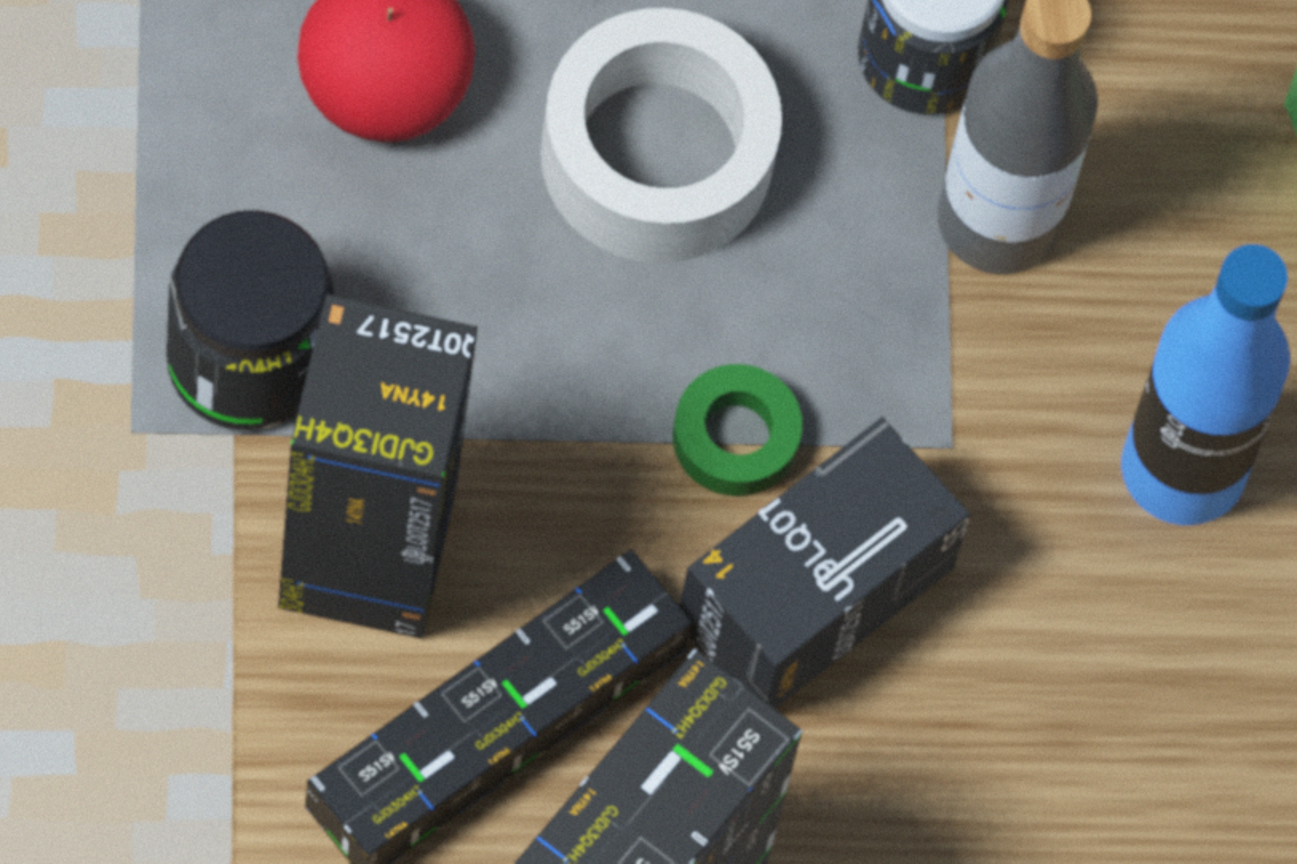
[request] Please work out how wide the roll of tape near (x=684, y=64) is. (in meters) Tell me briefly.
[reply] Maybe 0.11 metres.
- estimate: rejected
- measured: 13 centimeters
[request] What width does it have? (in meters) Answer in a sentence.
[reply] The stated value is 0.13 metres.
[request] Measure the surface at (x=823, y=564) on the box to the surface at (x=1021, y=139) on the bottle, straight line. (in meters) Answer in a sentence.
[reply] I get 0.25 metres.
